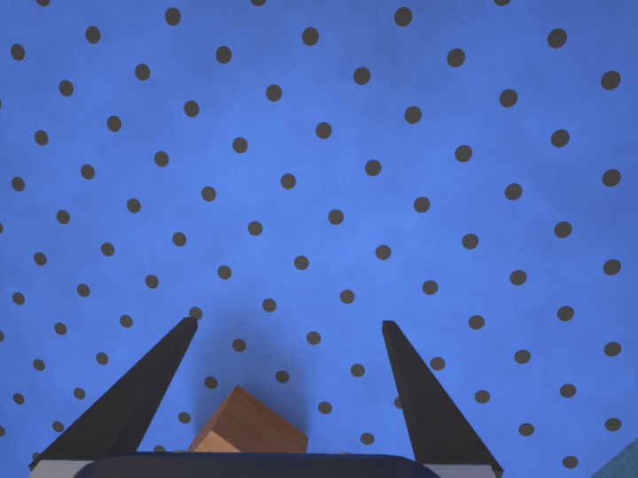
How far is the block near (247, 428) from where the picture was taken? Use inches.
6.7 in
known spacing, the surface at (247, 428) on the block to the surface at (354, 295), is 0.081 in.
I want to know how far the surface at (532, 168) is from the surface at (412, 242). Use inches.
2.8 in
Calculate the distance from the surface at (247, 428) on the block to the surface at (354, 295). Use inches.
It looks closer to 3.8 in, so I'd double-check that 0.081 in.
